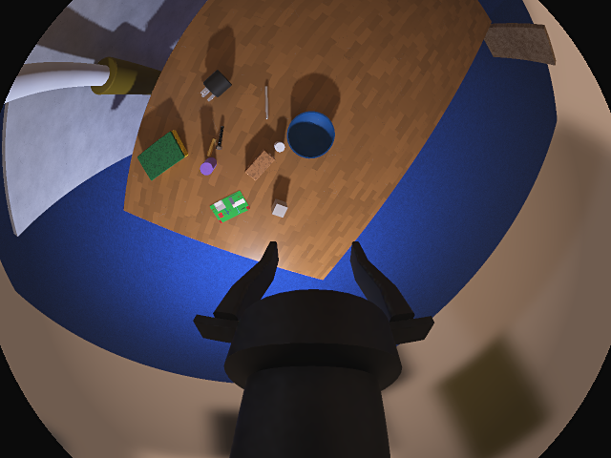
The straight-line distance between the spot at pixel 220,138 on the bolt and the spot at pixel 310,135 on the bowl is 7.5 in.
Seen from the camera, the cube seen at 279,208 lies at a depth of 18.1 in.
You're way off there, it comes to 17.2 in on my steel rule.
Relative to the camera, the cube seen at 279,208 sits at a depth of 17.2 in.
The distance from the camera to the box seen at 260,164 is 14.9 in.
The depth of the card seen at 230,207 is 17.2 in.
